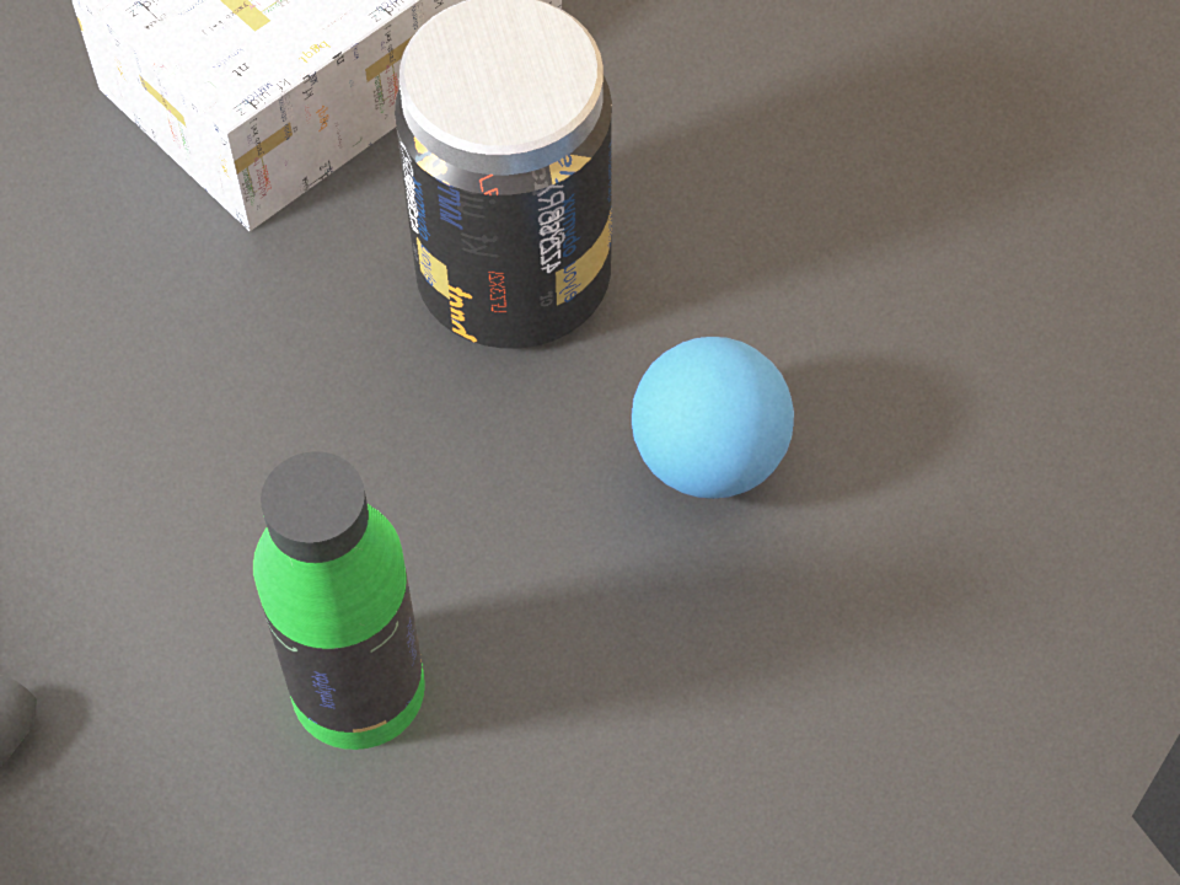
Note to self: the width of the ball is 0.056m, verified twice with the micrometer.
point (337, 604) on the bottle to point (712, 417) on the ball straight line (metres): 0.159
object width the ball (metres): 0.056
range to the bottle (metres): 0.661
